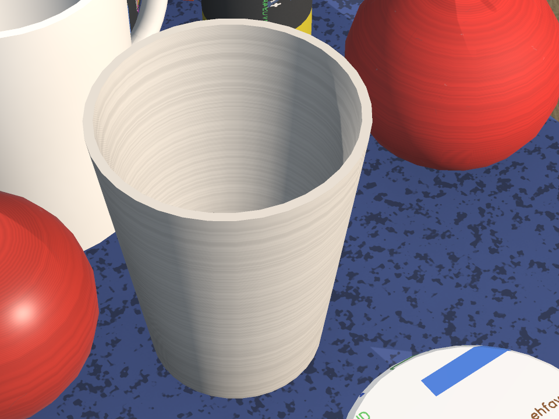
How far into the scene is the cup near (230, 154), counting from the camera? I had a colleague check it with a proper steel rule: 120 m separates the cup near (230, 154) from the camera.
It looks closer to 0.46 m, so I'd double-check that 120 m.

